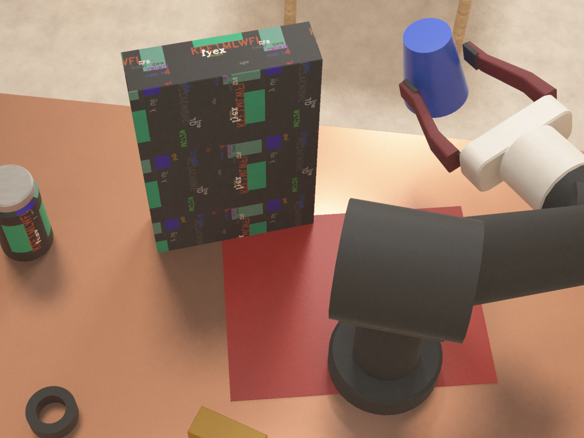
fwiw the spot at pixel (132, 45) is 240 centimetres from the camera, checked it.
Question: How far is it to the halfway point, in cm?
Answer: 120

